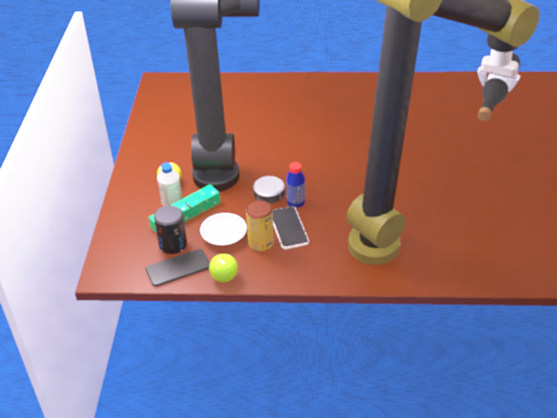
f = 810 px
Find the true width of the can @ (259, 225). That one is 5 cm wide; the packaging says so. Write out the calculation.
Physical size ≈ 5.0 cm, as given
No estimate is needed, so the answer is 5.0 cm.
